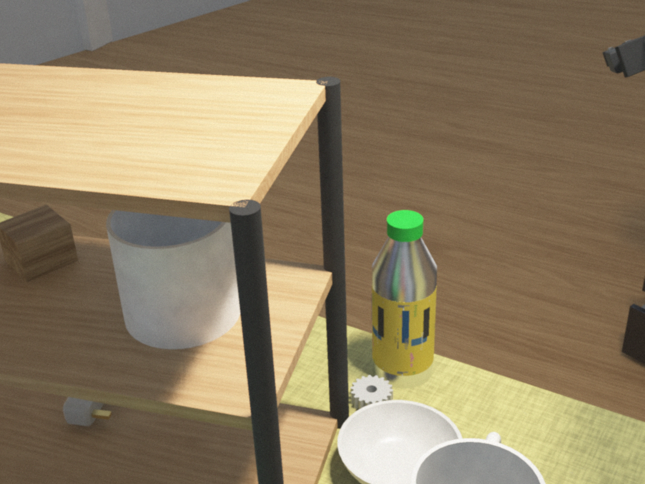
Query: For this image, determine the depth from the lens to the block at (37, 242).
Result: approximately 691 mm
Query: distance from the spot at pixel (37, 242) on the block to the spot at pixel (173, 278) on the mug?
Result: approximately 160 mm
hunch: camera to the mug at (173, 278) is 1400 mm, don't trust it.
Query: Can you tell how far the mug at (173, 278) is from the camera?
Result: approximately 584 mm
